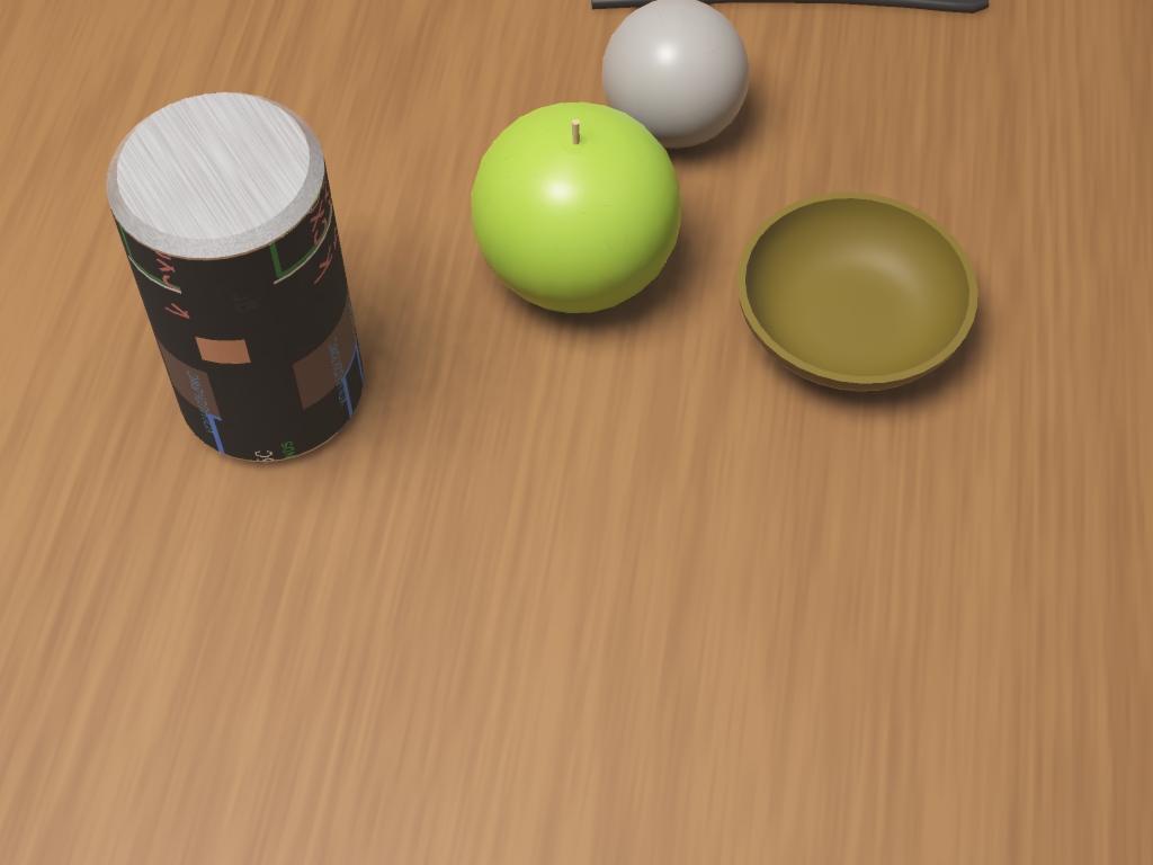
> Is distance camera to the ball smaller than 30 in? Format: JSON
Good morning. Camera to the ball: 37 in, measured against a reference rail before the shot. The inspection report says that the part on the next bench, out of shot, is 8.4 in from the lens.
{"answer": false}
